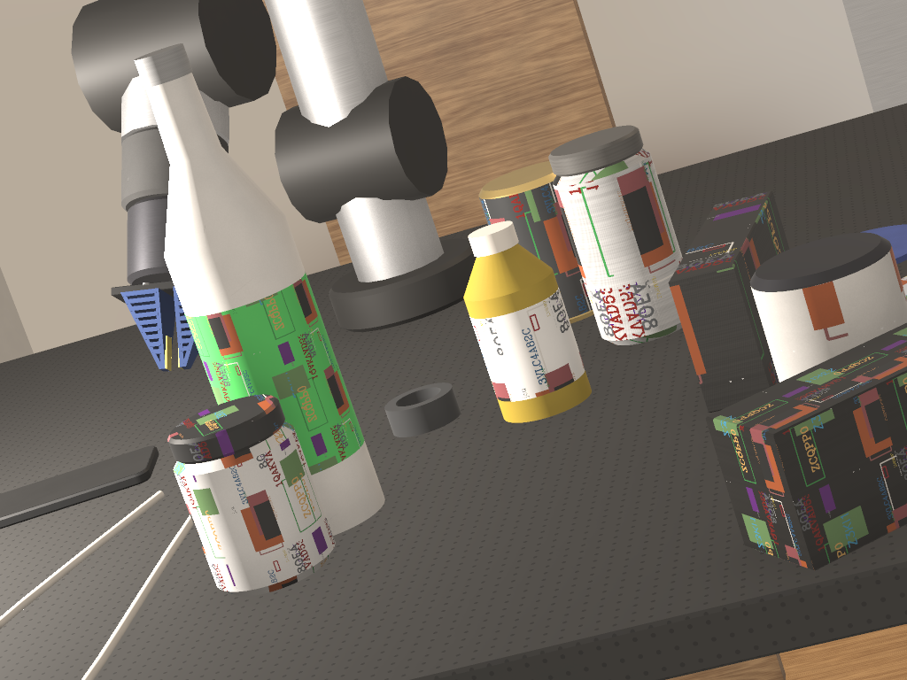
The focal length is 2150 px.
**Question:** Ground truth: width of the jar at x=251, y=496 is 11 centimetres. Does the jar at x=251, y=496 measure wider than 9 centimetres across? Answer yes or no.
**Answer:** yes

